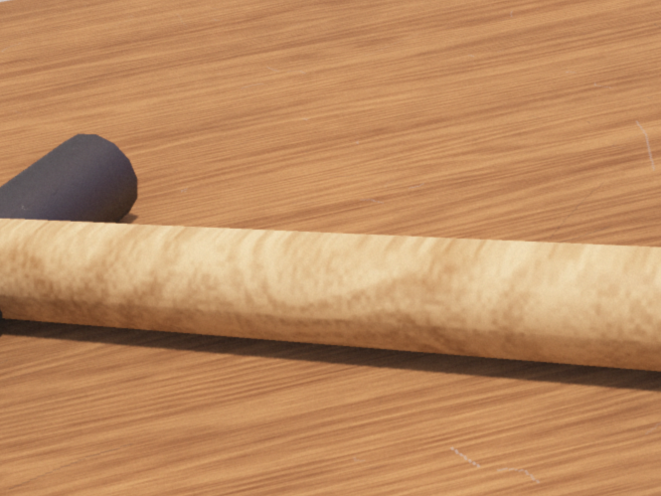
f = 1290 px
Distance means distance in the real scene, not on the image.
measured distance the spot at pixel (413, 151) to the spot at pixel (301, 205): 44 millimetres.
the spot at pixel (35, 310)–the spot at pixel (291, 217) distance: 80 millimetres.
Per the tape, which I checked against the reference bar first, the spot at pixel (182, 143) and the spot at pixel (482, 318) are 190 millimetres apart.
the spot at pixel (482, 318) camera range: 263 millimetres.
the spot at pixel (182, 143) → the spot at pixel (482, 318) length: 190 millimetres.
